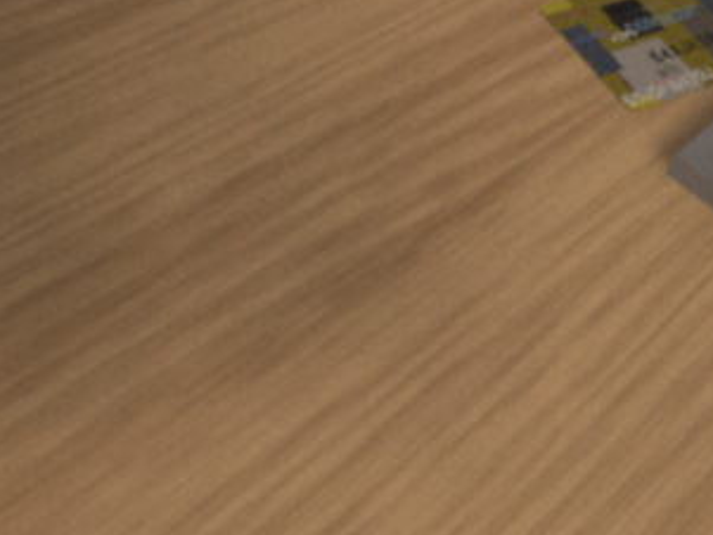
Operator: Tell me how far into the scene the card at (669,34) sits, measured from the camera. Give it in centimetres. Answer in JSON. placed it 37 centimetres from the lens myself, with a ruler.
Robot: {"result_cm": 37}
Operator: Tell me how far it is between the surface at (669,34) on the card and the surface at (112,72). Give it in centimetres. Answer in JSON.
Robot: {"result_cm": 20.2}
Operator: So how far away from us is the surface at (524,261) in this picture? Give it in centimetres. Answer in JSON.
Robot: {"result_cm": 29.8}
